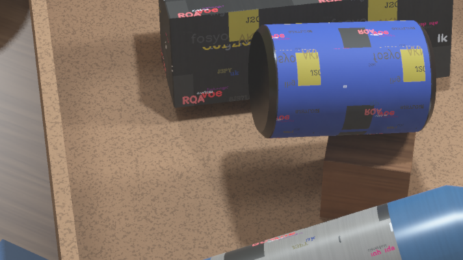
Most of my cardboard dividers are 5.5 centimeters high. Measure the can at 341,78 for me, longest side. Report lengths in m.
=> 0.124
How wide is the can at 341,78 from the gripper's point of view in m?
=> 0.072
